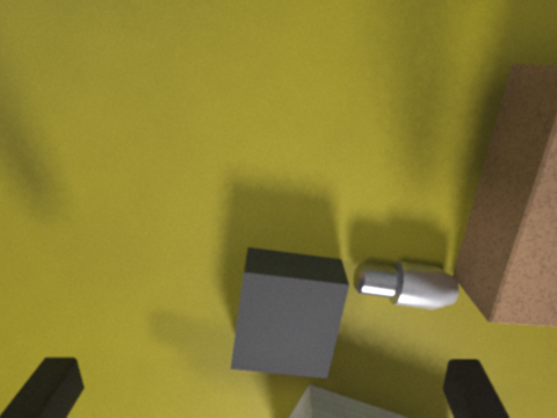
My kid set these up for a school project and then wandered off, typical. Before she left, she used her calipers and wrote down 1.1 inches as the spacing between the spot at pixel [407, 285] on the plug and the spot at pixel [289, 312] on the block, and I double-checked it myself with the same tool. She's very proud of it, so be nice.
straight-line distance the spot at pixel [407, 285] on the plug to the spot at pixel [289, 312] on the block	1.1 inches.
